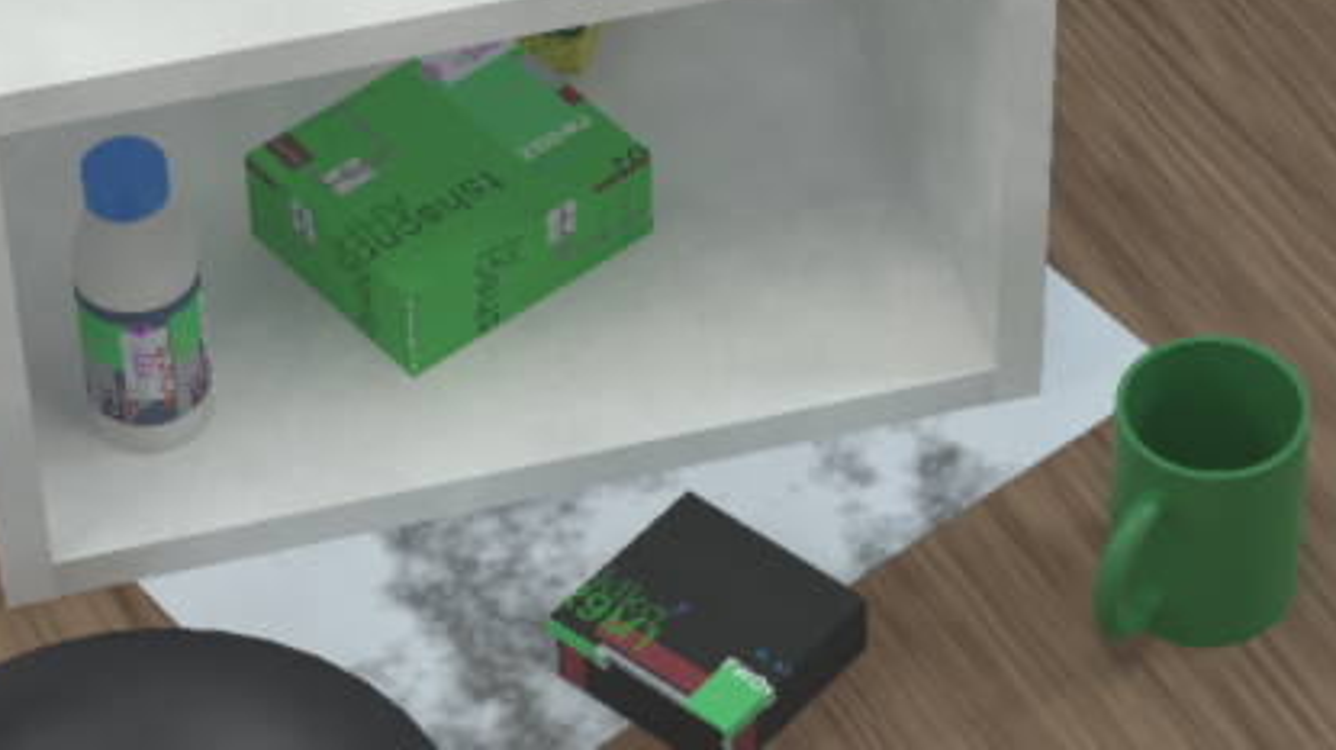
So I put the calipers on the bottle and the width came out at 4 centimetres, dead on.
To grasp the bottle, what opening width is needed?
4 centimetres

